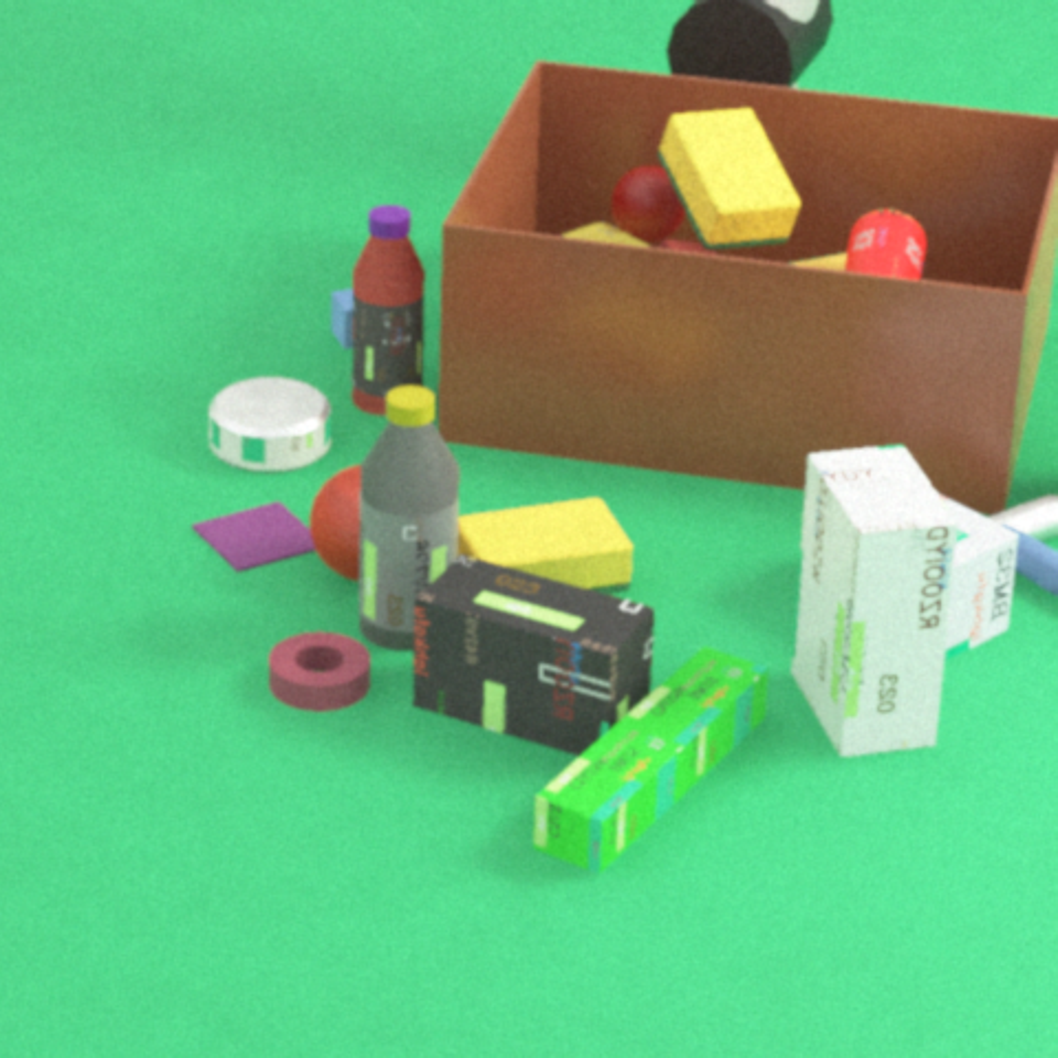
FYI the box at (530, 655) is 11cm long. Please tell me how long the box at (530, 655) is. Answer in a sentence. It's 11cm long.
